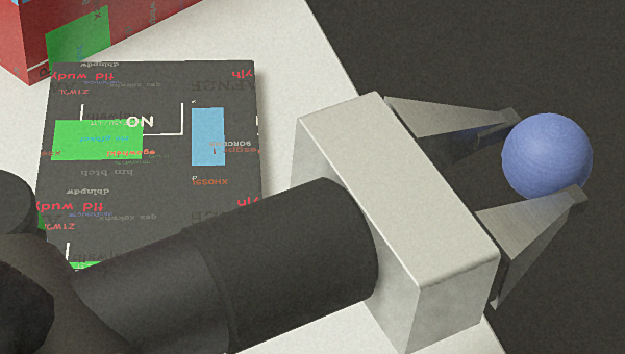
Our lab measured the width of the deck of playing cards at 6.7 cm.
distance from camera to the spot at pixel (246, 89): 85.8 cm
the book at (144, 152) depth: 80.4 cm
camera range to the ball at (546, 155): 54.6 cm
